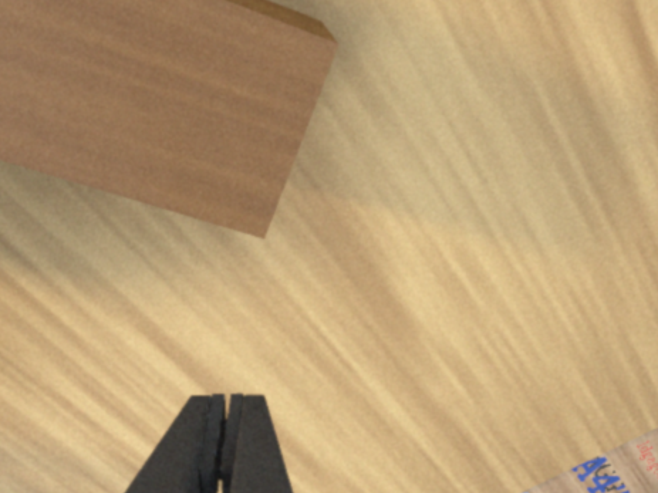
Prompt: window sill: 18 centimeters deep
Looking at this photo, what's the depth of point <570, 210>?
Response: 14.1 centimeters.

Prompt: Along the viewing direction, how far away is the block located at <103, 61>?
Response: 8.4 centimeters.

